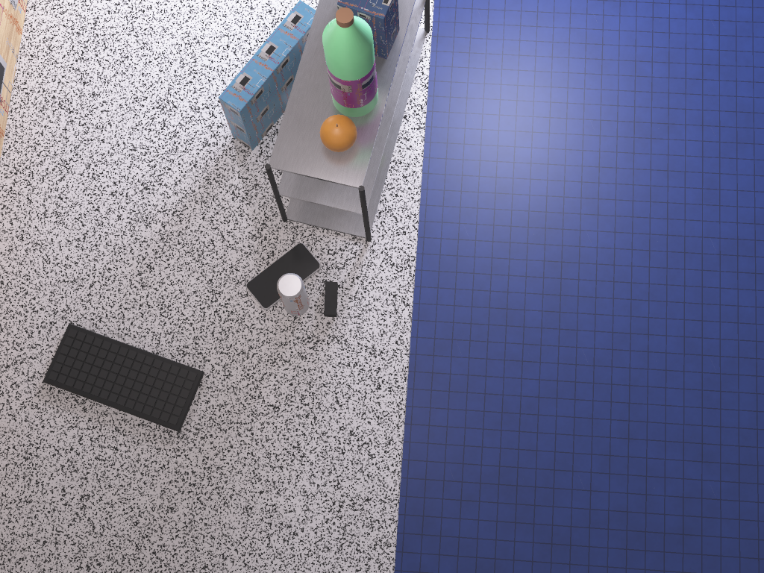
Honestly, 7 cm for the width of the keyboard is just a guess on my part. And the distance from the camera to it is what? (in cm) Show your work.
True size: about 12.7 cm
Endpoints: (112, 406), (134, 347)
Size in the image = sqrt((134 - 112)^2 + (406 - 347)^2) = 63 px
Focal length: about 1260 px
Depth = focal length * true size / size in the image = 1260 * 12.7 / 63 = 254.0 cm
